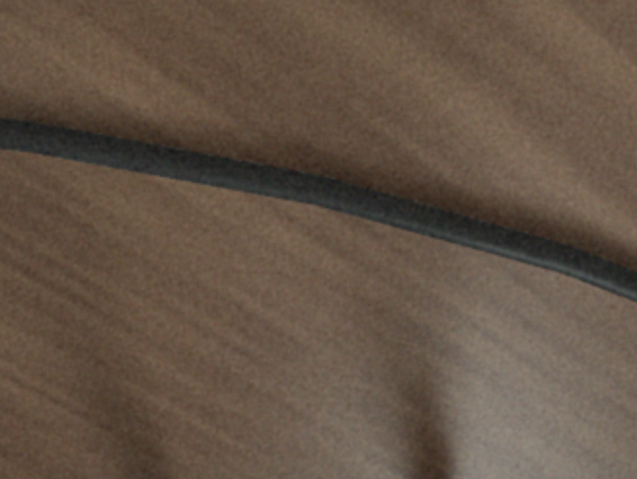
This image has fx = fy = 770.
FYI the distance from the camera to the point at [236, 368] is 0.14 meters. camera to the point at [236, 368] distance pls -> 0.14 meters
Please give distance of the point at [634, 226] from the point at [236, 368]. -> 0.072 meters
